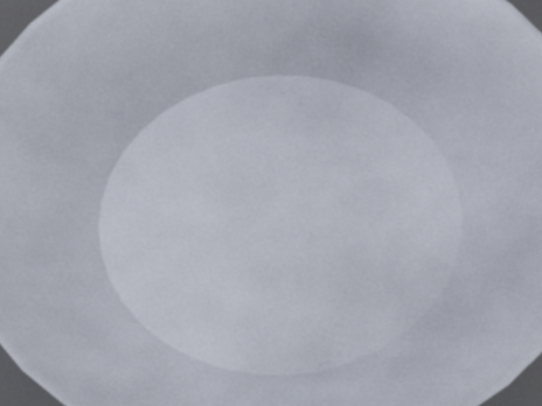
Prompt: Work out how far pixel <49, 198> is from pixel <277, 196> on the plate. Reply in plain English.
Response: It's about 6.3 cm.

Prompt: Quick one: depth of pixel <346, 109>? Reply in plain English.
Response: I'd estimate 77.5 cm.

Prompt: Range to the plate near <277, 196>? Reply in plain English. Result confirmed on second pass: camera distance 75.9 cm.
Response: Depth: 75.9 cm.

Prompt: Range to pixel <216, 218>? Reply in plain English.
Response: Depth: 75.5 cm.

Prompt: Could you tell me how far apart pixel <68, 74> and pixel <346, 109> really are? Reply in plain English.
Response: It comes to 7.9 cm.

